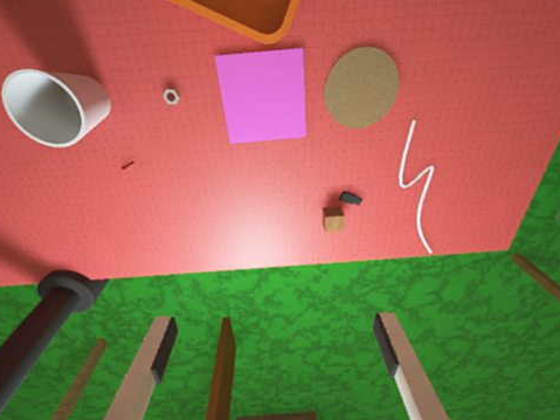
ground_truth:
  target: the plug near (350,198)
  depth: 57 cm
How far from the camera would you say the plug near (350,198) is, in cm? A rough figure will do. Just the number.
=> 57
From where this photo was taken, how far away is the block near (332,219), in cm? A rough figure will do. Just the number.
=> 56
